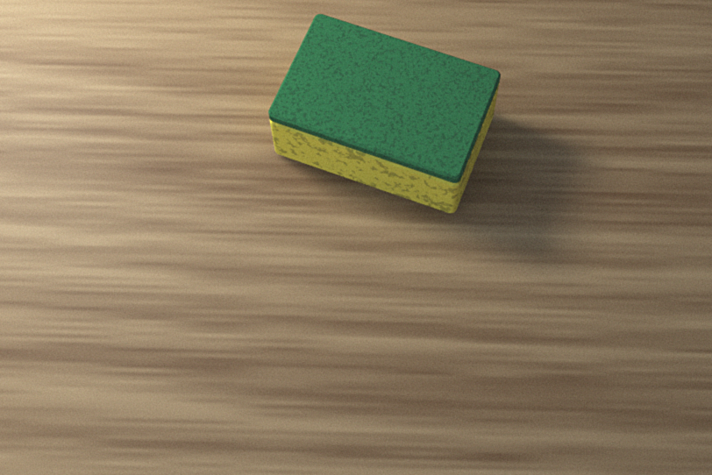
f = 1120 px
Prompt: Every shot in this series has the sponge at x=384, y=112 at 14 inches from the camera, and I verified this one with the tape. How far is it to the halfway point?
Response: 7 inches.

